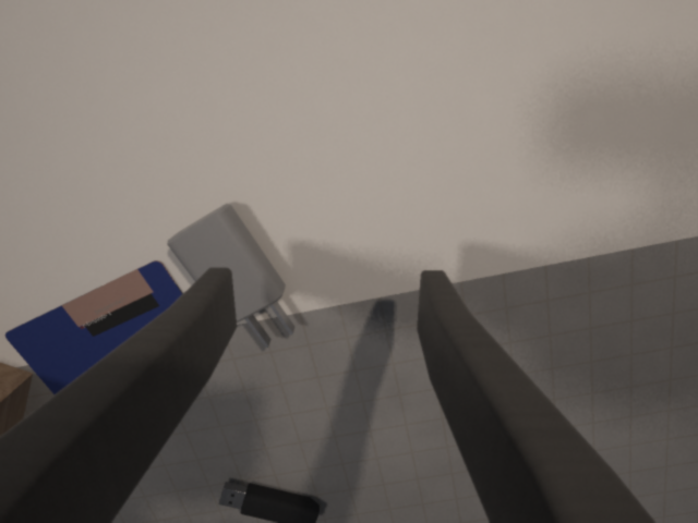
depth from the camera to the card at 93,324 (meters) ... 0.203
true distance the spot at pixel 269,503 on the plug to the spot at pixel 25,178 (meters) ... 0.189
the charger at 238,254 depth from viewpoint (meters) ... 0.175
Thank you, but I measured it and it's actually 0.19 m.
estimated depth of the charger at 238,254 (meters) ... 0.19
